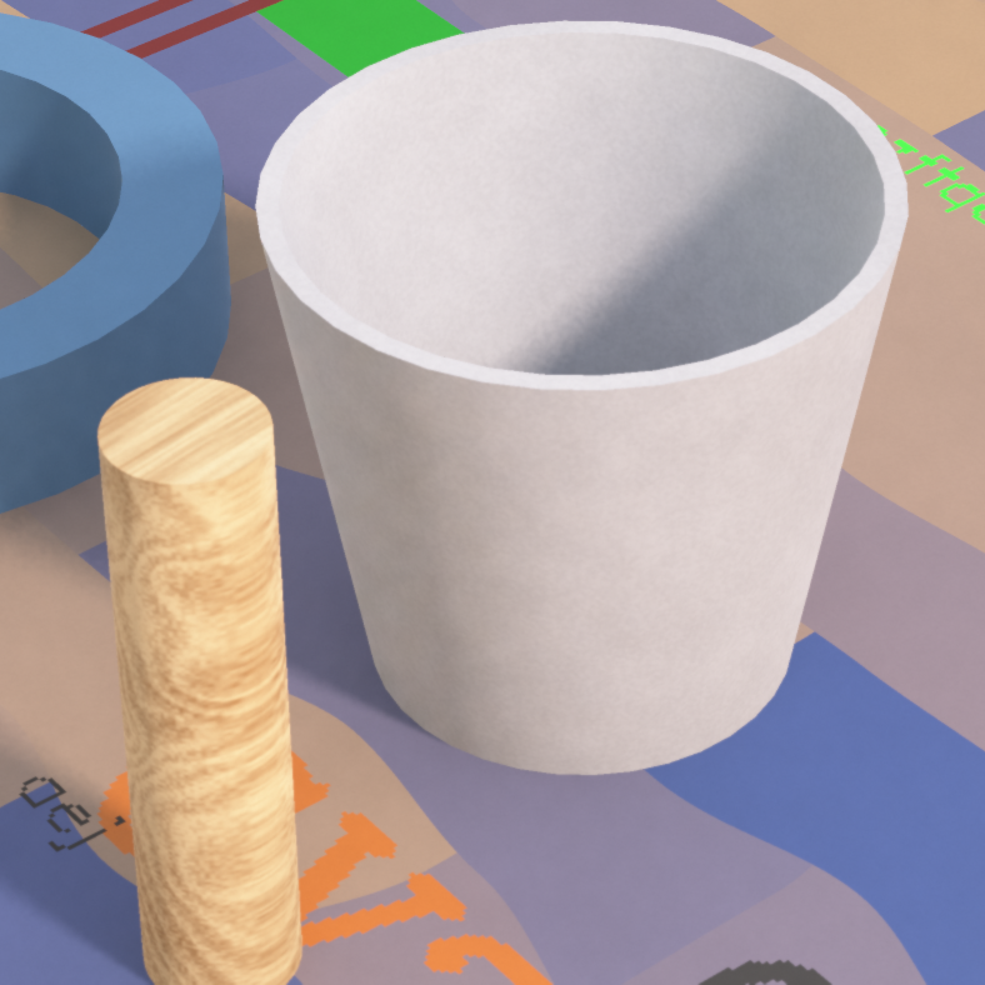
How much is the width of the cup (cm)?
About 7.7 centimetres.
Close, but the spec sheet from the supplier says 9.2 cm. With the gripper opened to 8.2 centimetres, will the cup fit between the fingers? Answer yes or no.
No.
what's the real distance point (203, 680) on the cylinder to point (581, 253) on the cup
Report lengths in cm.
About 14.1 centimetres.
